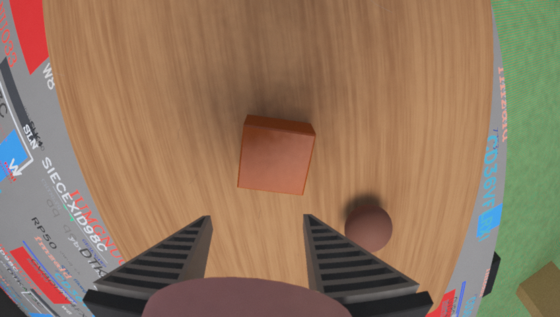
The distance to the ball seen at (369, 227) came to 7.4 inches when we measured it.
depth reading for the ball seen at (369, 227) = 7.4 inches
